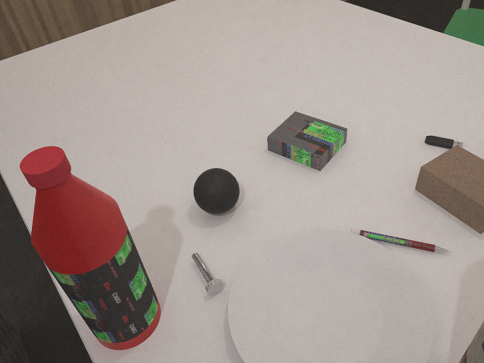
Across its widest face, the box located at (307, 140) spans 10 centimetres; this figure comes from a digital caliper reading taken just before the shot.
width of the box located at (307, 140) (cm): 10
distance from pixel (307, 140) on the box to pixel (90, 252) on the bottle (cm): 38.6
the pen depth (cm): 50.9
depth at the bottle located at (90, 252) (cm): 34.2
